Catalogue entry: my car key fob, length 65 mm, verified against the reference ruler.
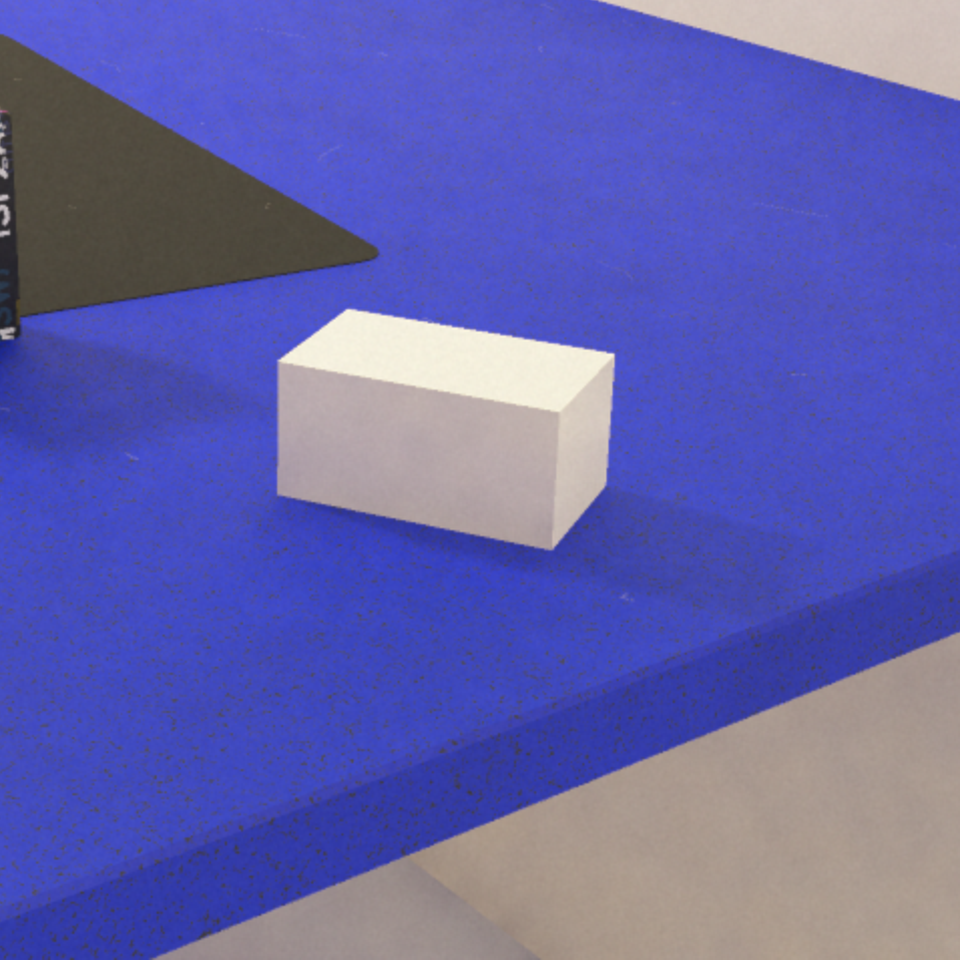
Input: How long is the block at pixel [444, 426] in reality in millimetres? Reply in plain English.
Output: It measures roughly 101 mm.
